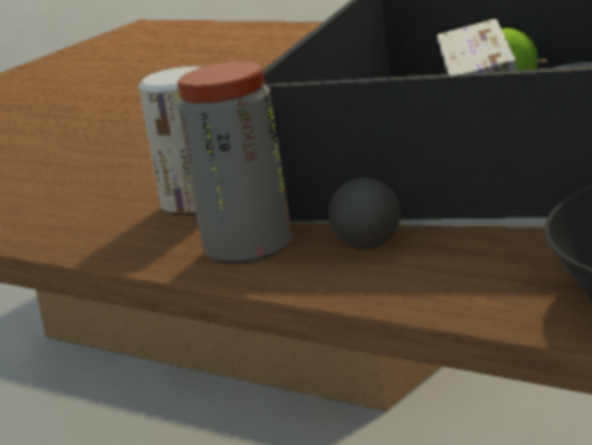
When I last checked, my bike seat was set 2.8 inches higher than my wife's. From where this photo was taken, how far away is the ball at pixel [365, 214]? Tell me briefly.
44.6 inches from the camera.
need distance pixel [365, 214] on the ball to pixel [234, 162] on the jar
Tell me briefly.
Around 4.3 inches.
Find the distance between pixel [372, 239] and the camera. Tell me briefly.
Close to 45 inches.
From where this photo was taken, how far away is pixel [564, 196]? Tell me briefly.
Roughly 45.6 inches.
